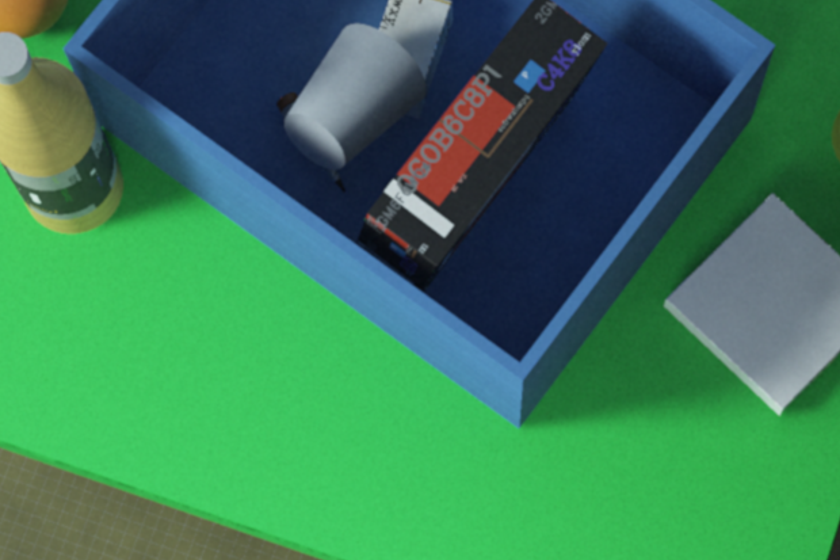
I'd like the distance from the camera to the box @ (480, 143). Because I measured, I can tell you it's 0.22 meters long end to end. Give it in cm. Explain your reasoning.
Physical size = 22.0 cm (given)
Edge pixels: (385, 265), (575, 18)
Apparent size = sqrt((575 - 385)^2 + (265 - 18)^2) = 312 px
Focal length ≈ 2670 px
Depth = focal length * physical size / apparent size = 2670 * 22.0 / 312 = 188.3 cm
